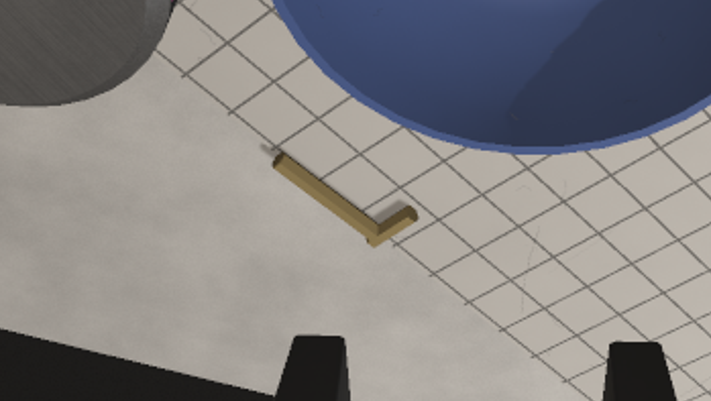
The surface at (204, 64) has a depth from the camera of 39 centimeters.
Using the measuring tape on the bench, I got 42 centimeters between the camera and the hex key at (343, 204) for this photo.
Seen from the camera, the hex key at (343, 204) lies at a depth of 42 centimeters.
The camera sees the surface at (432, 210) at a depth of 42 centimeters.
